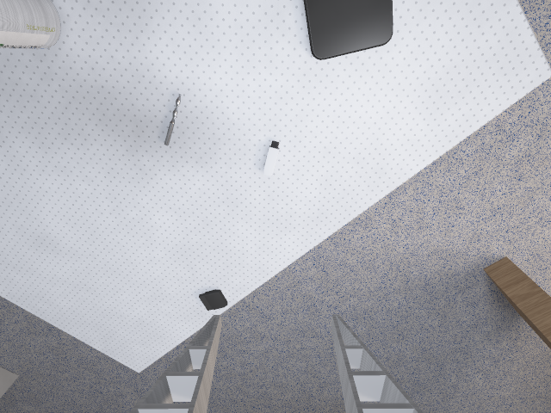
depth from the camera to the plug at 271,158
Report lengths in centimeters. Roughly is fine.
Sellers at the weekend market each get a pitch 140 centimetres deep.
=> 33
